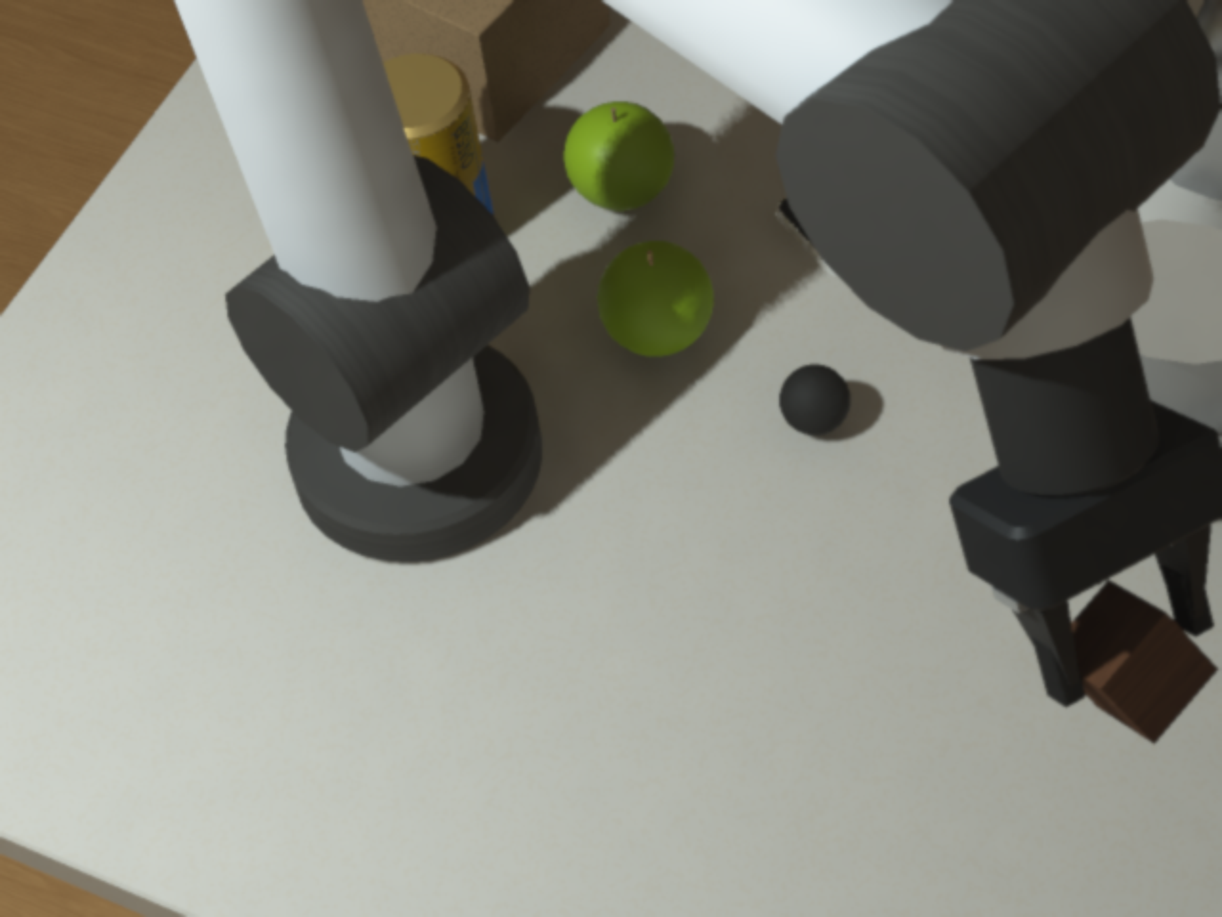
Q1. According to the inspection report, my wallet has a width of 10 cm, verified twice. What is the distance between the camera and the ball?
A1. Somewhere near 144.1 cm.

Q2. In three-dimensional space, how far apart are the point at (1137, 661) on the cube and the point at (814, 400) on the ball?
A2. My estimate is 45.5 cm.

